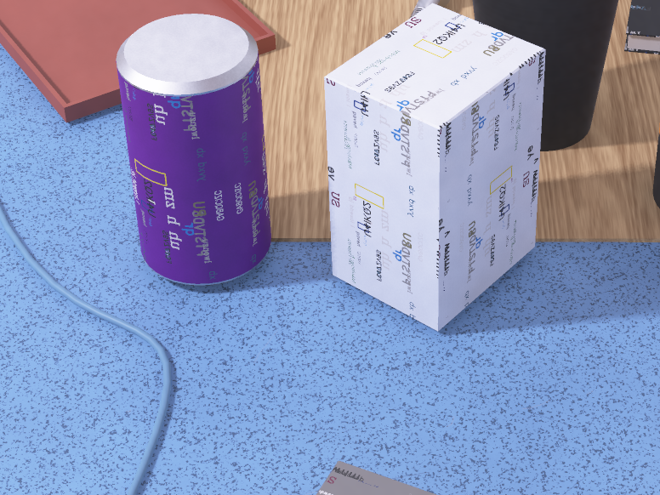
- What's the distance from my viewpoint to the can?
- Roughly 77.2 cm.
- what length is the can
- Roughly 13.3 cm.
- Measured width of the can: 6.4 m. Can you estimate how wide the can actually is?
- That 6.4 m doesn't fit this picture. I'd estimate 6.4 cm.
